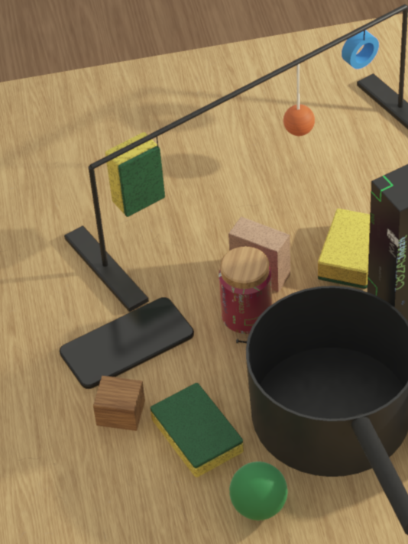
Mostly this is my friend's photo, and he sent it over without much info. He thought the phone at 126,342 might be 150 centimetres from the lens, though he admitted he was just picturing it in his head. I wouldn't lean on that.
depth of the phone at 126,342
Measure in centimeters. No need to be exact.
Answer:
204 centimetres
